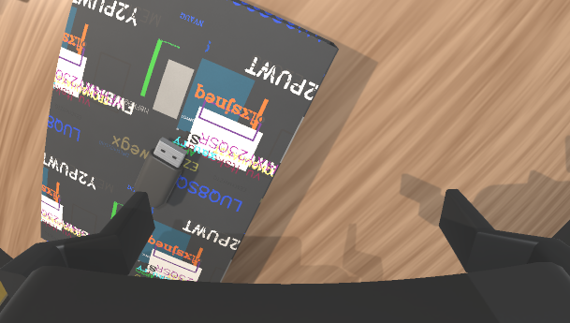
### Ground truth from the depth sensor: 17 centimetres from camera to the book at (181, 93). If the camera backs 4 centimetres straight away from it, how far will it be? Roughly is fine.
21 centimetres

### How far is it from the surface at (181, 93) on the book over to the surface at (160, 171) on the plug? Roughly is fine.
approximately 4 centimetres

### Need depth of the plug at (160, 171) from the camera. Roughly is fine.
approximately 18 centimetres

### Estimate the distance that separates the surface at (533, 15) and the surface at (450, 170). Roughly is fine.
approximately 11 centimetres

